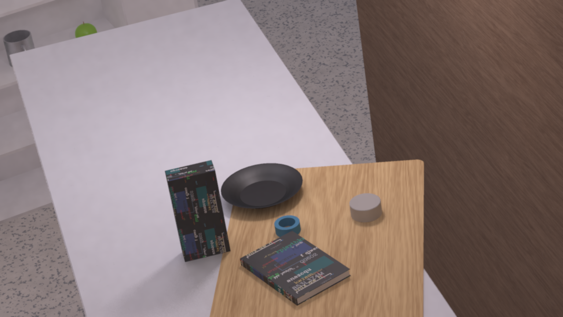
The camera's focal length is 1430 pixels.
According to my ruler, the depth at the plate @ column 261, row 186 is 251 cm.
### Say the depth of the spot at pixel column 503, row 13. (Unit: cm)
240 cm

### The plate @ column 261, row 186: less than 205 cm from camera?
Nope

